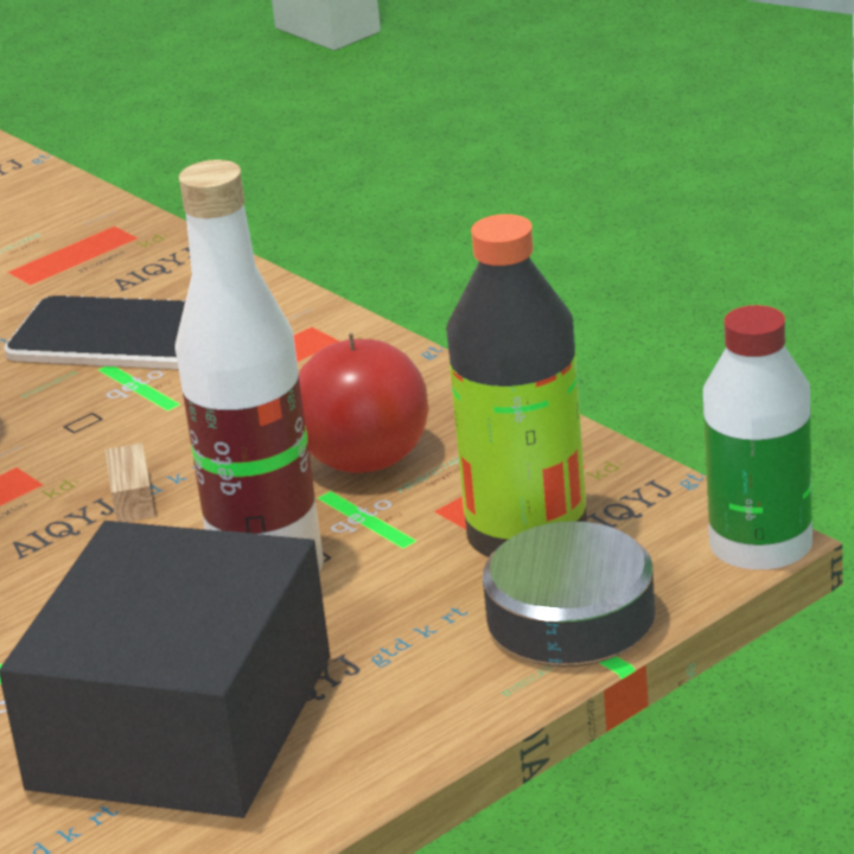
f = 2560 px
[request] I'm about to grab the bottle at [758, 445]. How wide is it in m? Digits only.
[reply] 0.05
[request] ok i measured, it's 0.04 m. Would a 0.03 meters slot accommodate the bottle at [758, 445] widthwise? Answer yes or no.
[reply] no
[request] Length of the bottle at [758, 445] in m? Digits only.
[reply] 0.11
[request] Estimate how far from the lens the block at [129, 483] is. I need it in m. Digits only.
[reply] 1.07
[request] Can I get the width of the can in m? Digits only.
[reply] 0.06
